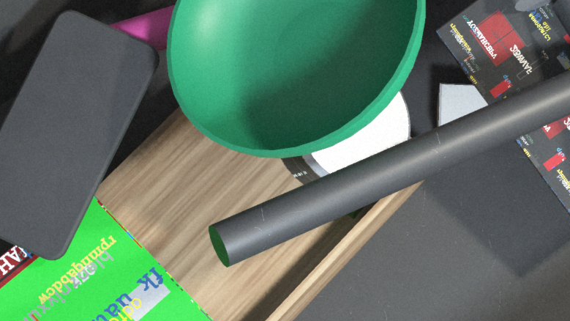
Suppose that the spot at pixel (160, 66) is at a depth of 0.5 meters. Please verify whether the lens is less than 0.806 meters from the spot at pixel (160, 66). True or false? True.
